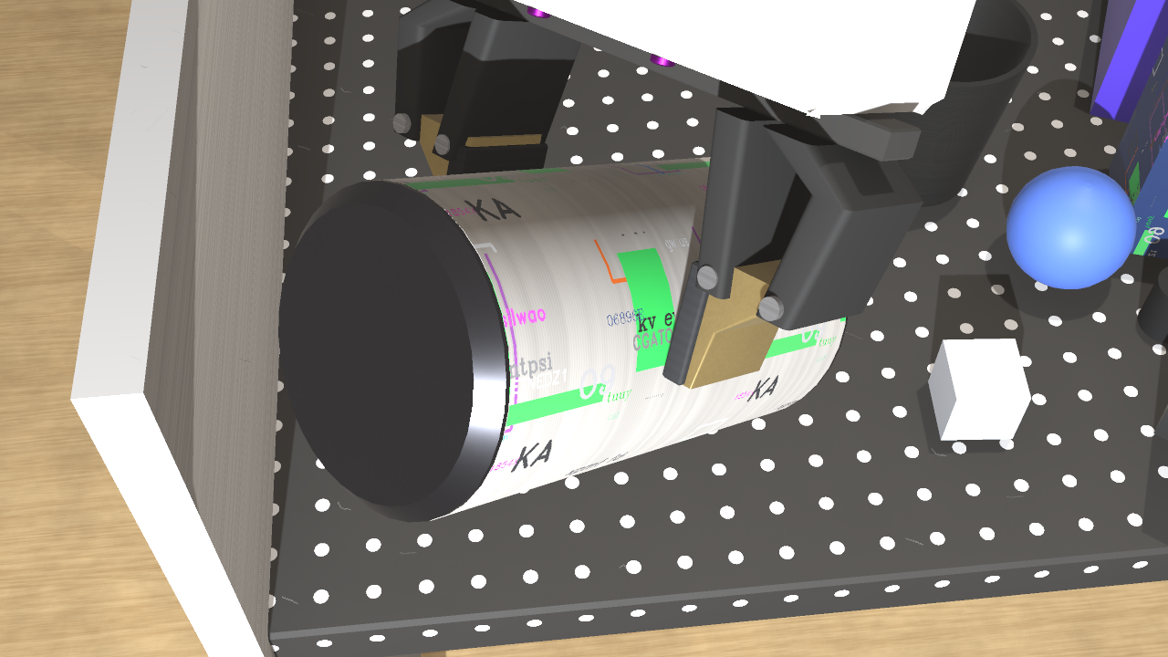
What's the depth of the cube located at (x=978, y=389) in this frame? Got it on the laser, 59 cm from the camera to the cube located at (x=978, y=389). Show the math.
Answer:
Depth = 59.0 cm (given)
Answer: 59.0 cm
